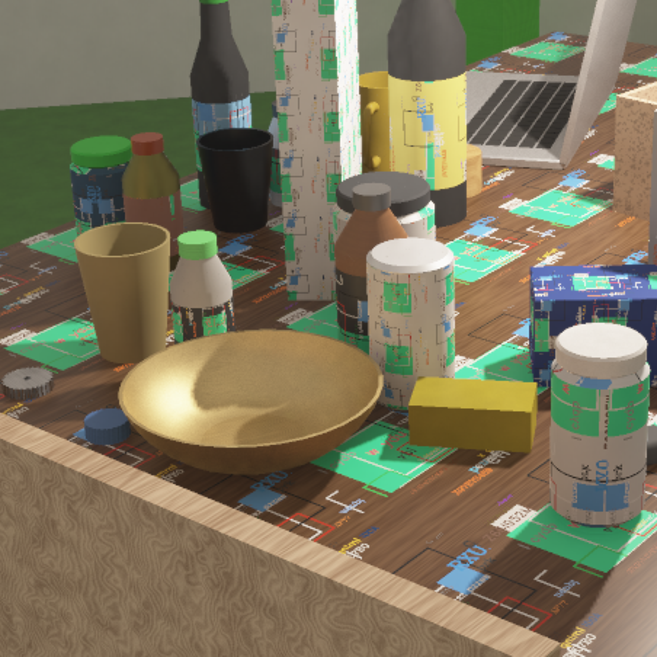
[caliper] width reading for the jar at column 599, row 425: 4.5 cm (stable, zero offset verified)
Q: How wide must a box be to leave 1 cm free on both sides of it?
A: 6.5 cm
